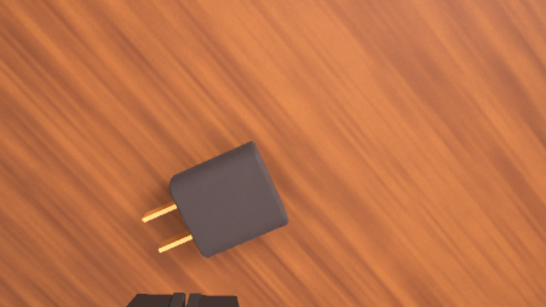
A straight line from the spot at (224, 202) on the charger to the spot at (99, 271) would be 64 mm long.
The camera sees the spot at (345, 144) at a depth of 160 mm.
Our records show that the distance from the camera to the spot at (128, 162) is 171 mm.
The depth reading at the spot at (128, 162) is 171 mm.
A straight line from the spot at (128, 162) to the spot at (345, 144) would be 89 mm long.
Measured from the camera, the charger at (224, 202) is 156 mm away.
